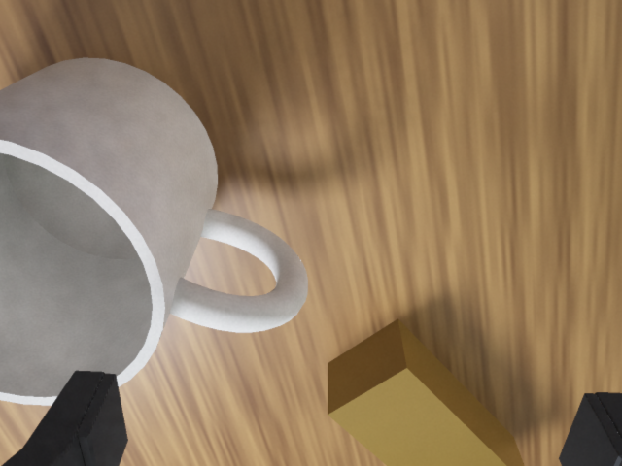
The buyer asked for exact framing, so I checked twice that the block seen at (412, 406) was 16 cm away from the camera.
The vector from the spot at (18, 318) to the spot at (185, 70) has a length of 7.2 cm.
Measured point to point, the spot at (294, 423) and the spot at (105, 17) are 14.2 cm apart.
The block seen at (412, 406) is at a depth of 16 cm.
